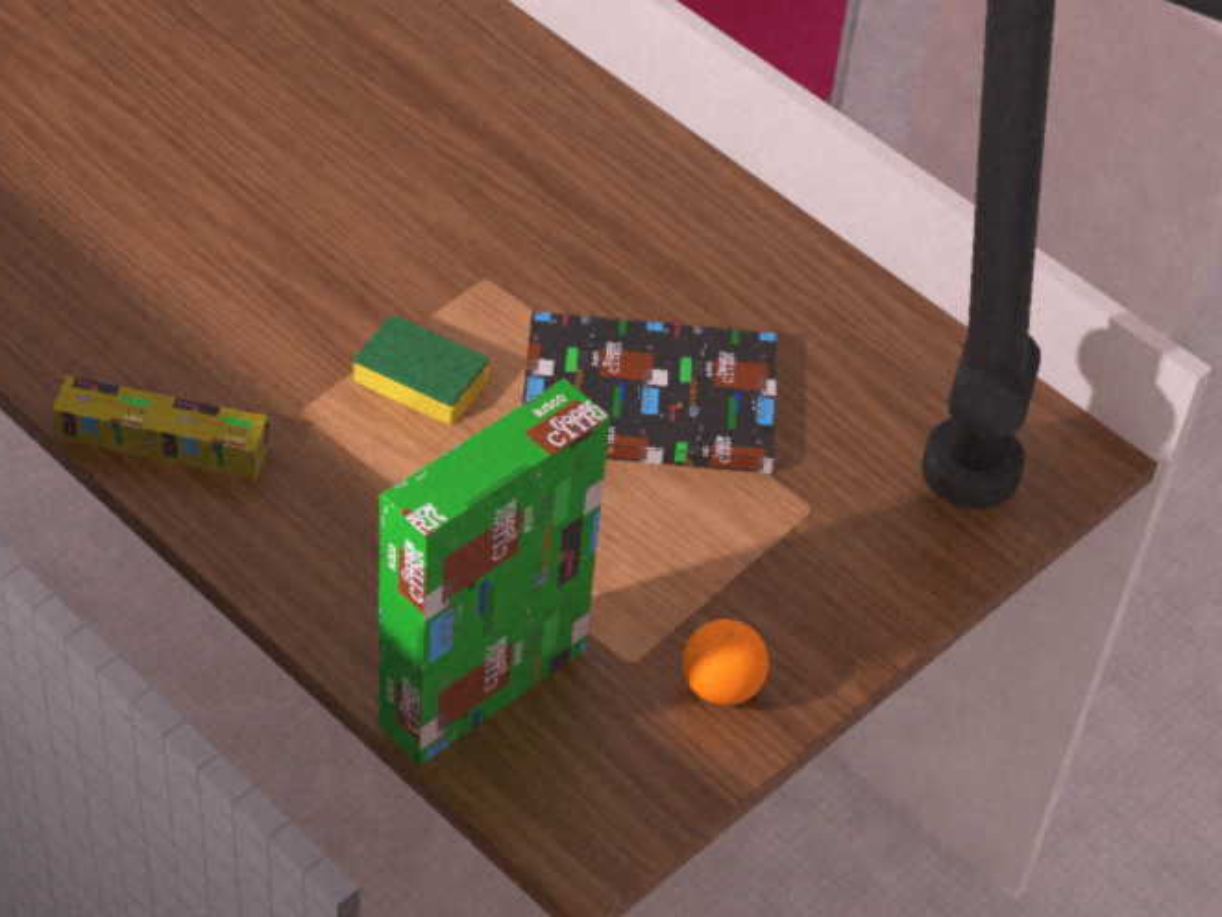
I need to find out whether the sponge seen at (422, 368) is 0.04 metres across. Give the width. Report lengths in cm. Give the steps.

Distance ~ 254.2 cm
Endpoints: (405, 403), (436, 335)
Span in the image = sqrt((436 - 405)**2 + (403 - 335)**2) = 75 px
Focal length ~ 2680 px
Physical span = distance * span in the image / focal length = 254.2 * 75 / 2680 = 7.1 cm
